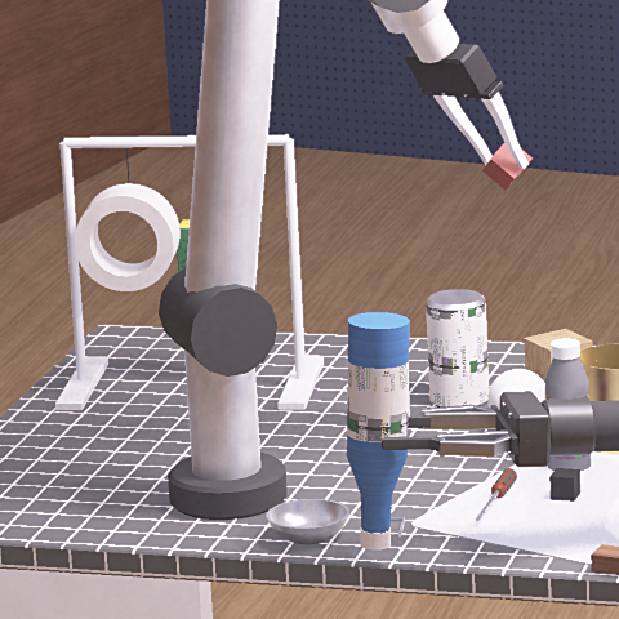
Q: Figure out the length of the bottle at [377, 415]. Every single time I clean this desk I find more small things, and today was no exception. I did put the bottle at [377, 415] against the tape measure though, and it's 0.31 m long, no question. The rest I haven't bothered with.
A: 0.31 m
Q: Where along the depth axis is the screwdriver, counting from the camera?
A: Approximately 5.19 m
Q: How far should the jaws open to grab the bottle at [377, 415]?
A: Approximately 0.08 m
